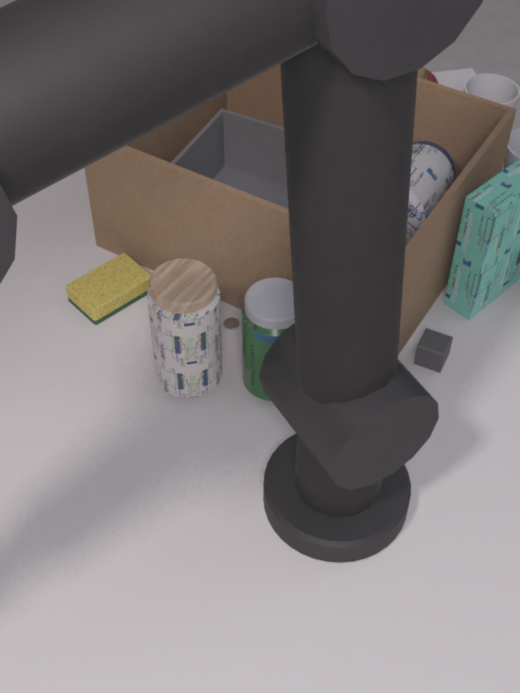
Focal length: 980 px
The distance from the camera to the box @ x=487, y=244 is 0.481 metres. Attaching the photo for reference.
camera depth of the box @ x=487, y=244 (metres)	0.481
